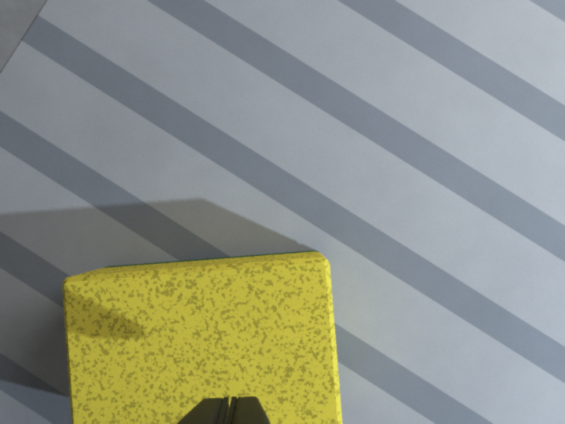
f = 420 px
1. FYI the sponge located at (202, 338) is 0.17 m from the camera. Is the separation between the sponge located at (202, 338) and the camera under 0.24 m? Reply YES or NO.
YES.
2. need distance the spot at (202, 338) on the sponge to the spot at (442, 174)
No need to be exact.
0.14 m.
